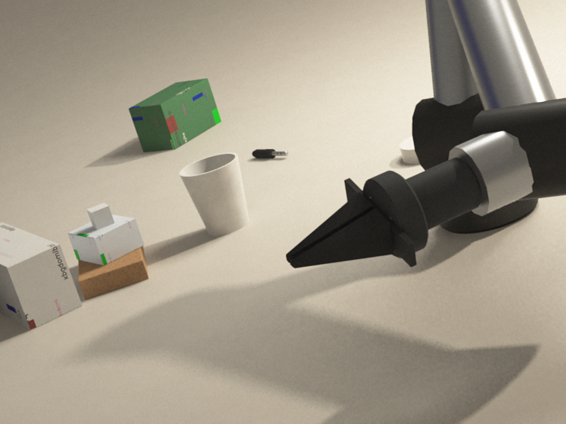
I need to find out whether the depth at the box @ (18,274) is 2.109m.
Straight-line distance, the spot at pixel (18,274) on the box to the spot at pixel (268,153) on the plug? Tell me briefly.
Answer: About 0.506m apart.
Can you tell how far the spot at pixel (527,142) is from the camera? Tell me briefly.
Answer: Somewhere near 1.211m.
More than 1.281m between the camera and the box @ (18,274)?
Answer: Yes.
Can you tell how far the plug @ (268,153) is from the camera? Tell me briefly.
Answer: Roughly 2.025m.
